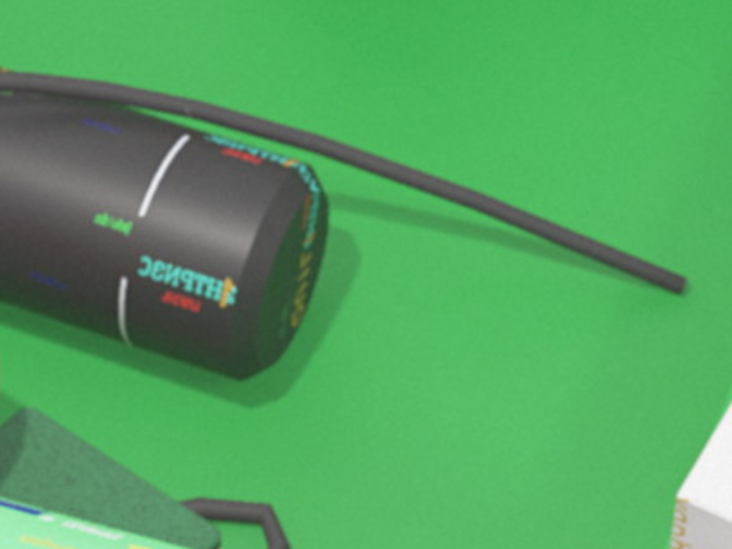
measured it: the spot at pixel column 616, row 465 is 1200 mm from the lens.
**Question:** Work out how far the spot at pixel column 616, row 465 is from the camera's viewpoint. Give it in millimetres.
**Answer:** 1200 mm

